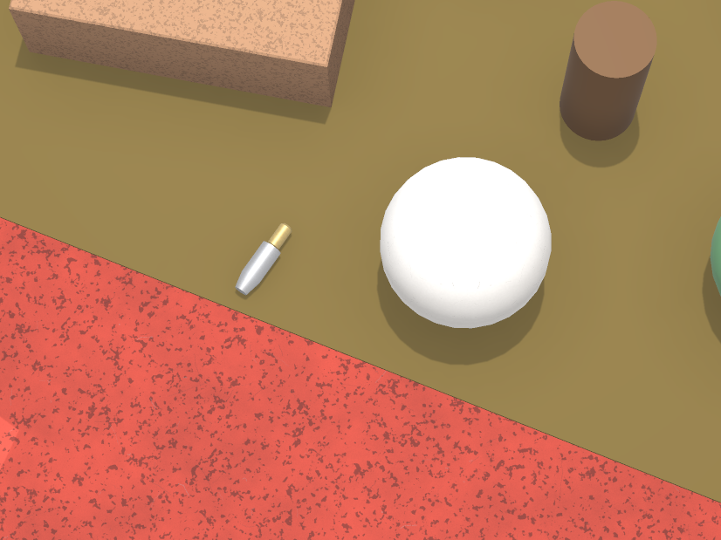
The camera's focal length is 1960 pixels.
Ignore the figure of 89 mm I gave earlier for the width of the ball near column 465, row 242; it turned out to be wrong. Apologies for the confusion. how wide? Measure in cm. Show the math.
Depth ≈ 74.9 cm
Endpoints: (381, 242), (550, 242)
Apparent size = 550 - 381 = 169 px
Physical size = depth · apparent size / focal length = 74.9 · 169 / 1960 = 6.5 cm
